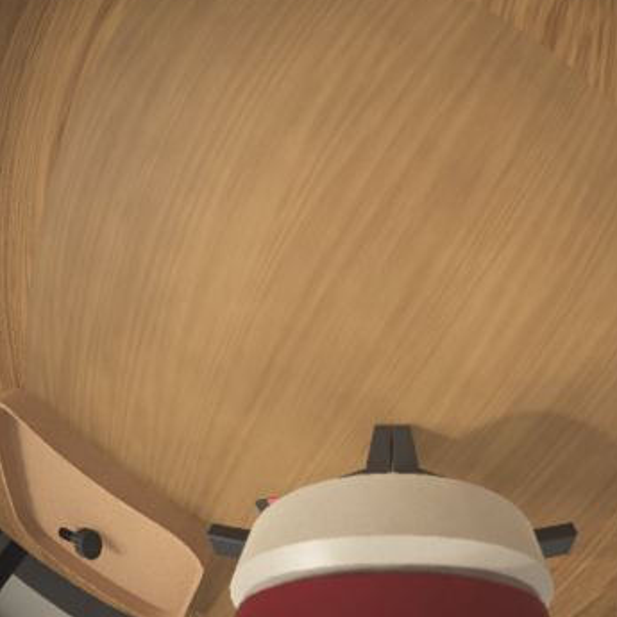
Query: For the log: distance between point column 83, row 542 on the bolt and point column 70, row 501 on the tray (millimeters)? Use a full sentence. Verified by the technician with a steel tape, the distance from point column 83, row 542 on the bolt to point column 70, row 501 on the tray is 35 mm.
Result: Measured point to point, point column 83, row 542 on the bolt and point column 70, row 501 on the tray are 35 mm apart.
